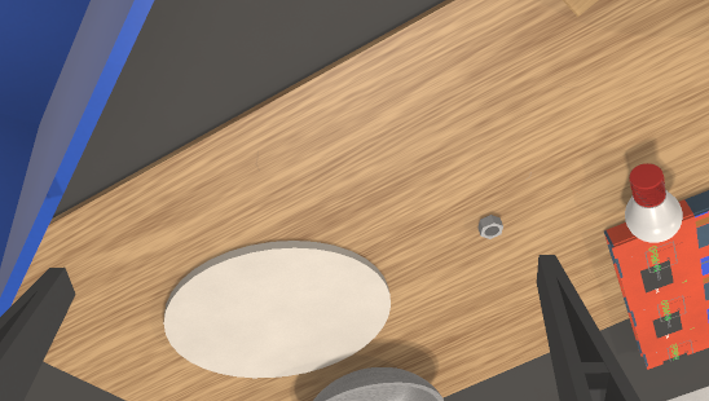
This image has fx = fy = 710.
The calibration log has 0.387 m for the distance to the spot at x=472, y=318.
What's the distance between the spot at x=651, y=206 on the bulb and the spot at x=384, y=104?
I get 0.132 m.
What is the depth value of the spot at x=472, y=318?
I'll go with the given 0.387 m.
